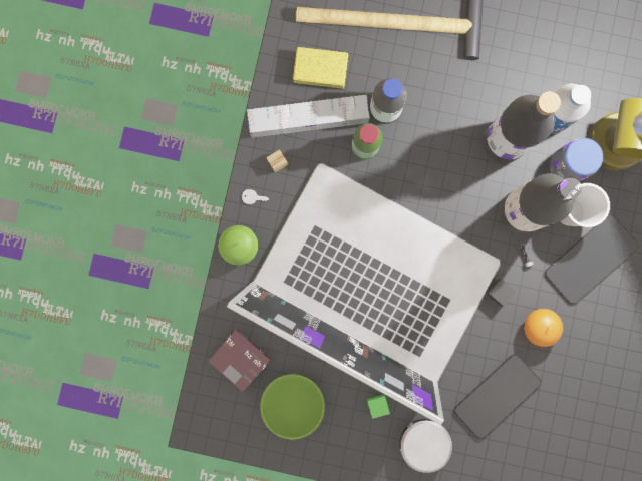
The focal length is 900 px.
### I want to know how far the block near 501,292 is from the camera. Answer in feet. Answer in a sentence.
The block near 501,292 sits 5 feet from the camera.

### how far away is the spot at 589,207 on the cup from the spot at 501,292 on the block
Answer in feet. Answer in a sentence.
The Euclidean distance from the spot at 501,292 on the block to the spot at 589,207 on the cup measures 0.7 feet.

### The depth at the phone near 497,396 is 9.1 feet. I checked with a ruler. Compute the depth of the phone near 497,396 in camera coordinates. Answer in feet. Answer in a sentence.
In camera coordinates, the phone near 497,396 has a depth of 9.1 feet.

